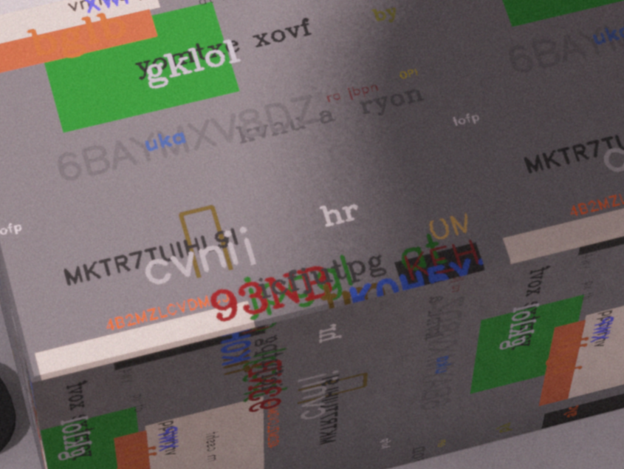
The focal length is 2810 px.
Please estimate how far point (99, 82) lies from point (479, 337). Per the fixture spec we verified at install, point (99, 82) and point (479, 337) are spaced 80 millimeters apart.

80 millimeters

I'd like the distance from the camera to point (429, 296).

Around 472 millimeters

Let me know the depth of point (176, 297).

Around 466 millimeters

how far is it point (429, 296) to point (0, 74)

Around 84 millimeters

